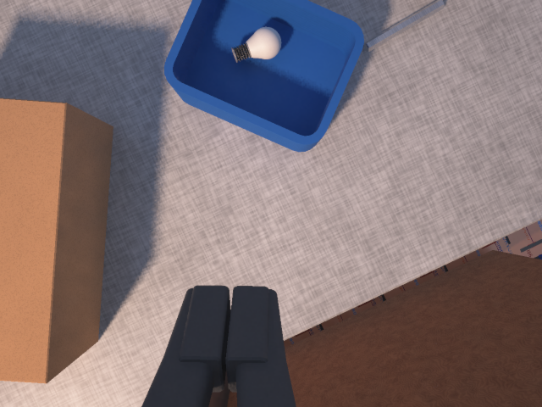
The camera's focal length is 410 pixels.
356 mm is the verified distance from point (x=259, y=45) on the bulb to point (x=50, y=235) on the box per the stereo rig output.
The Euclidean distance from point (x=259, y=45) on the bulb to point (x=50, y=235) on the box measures 356 mm.
